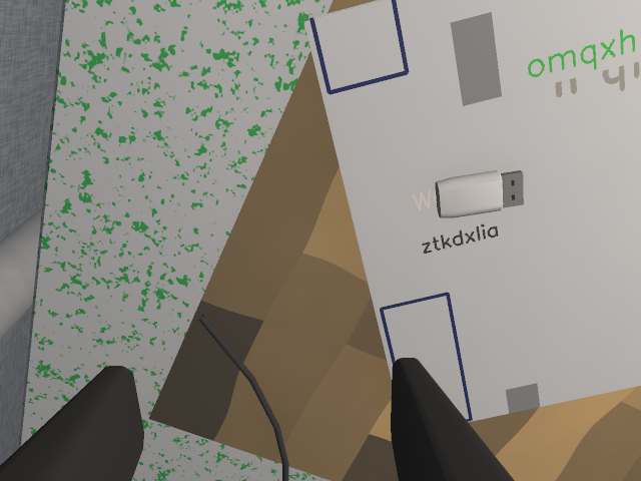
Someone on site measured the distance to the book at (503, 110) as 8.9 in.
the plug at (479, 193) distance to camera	9.1 in
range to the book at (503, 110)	8.9 in
